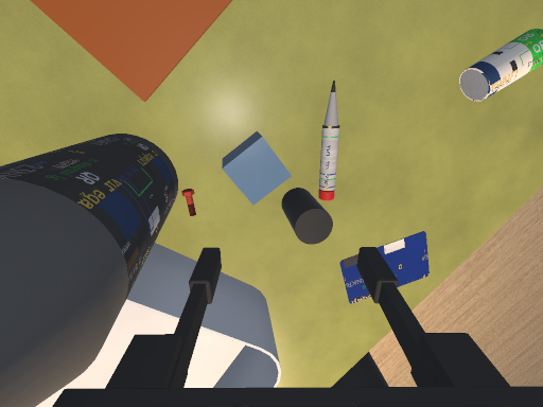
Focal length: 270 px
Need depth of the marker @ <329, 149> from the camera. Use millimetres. around 198 millimetres
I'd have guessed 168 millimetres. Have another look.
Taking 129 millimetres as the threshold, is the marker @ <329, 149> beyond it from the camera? yes
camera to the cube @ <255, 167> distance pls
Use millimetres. around 173 millimetres
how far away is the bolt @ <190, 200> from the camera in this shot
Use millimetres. around 201 millimetres
